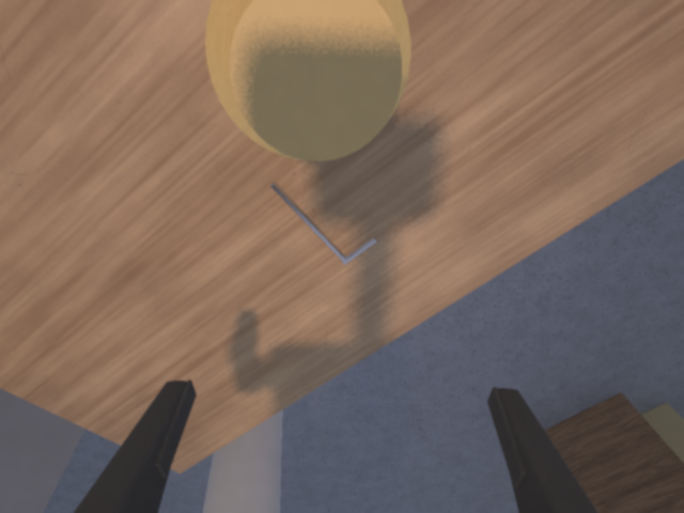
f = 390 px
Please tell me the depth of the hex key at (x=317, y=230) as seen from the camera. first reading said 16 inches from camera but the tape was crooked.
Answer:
About 7.6 inches.
